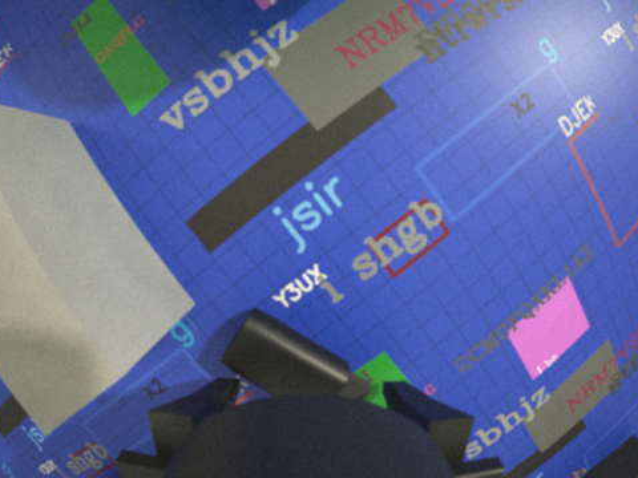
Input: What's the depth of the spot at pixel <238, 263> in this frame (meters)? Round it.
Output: 0.12
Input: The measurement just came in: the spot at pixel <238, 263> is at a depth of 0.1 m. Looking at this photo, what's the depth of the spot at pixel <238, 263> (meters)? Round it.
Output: 0.1
